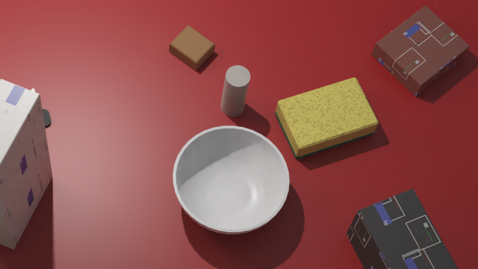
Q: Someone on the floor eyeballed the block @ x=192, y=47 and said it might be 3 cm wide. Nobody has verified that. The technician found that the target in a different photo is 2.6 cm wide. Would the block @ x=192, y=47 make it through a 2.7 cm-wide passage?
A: No
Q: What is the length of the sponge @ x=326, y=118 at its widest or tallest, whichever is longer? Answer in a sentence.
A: The span of the sponge @ x=326, y=118 along its longest direction is 10.1 cm.
